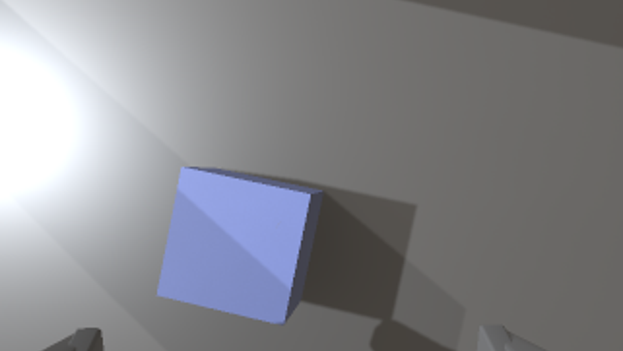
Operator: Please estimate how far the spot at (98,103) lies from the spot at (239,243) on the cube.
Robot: 8.2 centimeters.
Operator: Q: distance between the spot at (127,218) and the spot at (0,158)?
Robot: 5.1 centimeters.
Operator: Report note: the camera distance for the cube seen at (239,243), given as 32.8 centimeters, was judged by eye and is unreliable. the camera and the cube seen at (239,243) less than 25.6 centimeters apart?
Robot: Yes.
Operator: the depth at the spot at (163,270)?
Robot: 19.6 centimeters.
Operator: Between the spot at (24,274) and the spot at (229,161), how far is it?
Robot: 8.5 centimeters.
